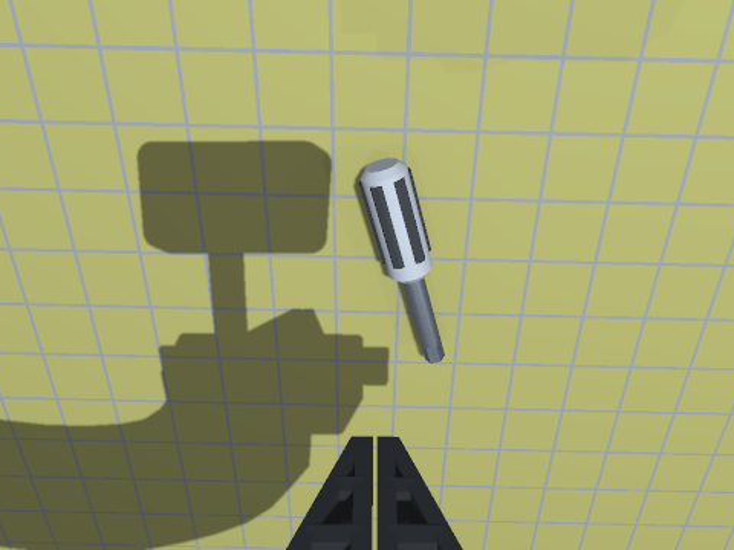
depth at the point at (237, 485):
36 centimetres
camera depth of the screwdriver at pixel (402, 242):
25 centimetres
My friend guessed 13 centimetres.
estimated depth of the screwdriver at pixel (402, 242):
25 centimetres
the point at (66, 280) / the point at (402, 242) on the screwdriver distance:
16 centimetres
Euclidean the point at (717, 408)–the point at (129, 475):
33 centimetres
